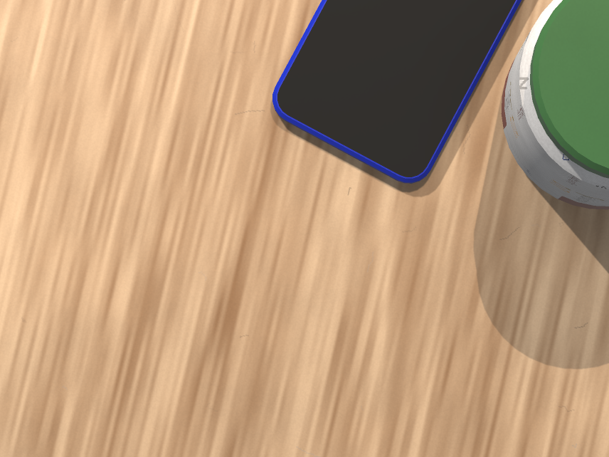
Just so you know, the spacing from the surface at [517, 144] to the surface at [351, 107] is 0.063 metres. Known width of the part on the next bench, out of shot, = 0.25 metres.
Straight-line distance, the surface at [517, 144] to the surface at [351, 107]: 0.063 metres.
